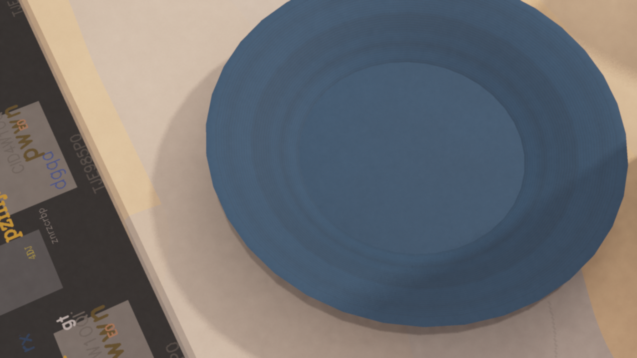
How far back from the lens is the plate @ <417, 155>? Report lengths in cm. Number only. 32.8
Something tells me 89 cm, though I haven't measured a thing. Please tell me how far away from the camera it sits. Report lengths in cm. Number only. 32.8
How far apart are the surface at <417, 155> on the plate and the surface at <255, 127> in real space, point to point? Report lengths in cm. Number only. 5.8
